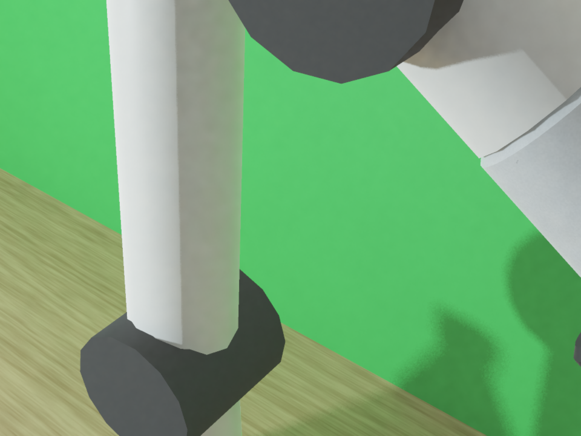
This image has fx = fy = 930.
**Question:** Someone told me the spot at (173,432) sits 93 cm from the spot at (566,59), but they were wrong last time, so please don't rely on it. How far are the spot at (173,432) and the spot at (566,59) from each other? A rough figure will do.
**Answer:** 29 cm.

